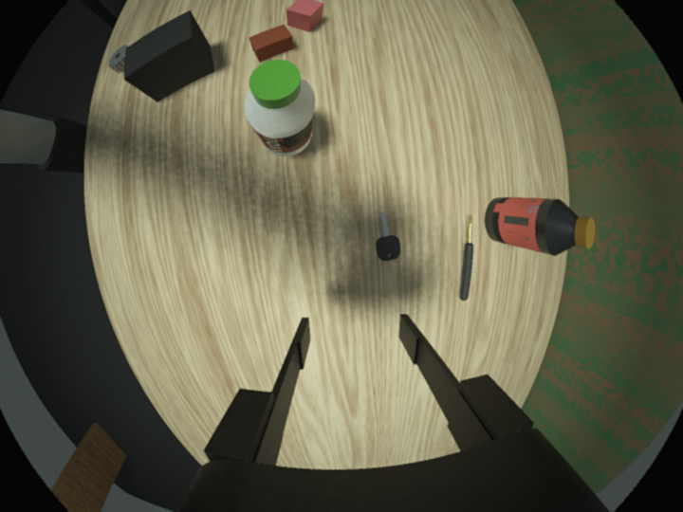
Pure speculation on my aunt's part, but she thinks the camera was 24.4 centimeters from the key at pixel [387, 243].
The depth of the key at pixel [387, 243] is 23.7 centimeters.
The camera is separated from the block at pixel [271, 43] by 15.5 centimeters.
